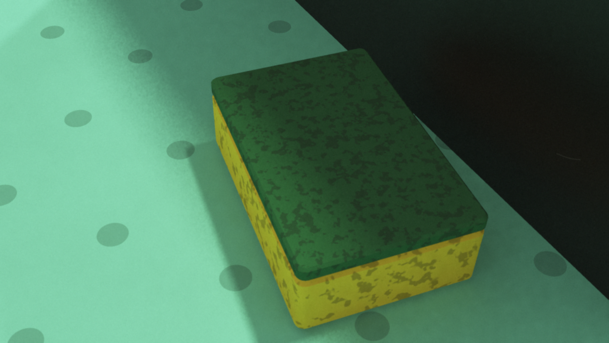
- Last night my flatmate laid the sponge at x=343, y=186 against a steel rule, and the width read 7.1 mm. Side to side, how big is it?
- Roughly 7.1 centimetres. The 7.1 mm figure must have the wrong number or unit.
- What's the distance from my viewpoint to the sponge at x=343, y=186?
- 24.4 centimetres.
